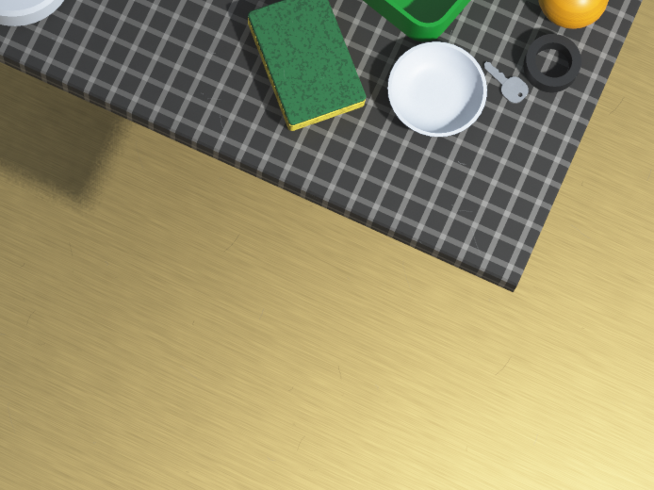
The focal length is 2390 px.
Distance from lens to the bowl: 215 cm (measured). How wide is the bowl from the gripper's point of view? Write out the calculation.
Distance from the camera = 215.0 cm (given)
Opposite edges: (388, 89), (486, 89)
Size in pixels = 486 − 388 = 98 px
True size = distance from the camera × size in pixels ÷ focal length = 215.0 × 98 ÷ 2390 = 8.8 cm
